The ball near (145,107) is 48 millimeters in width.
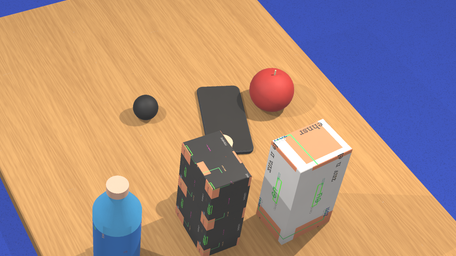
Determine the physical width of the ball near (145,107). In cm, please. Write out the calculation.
Physical size ≈ 4.8 cm (from the question)
So the width is 4.8 cm.
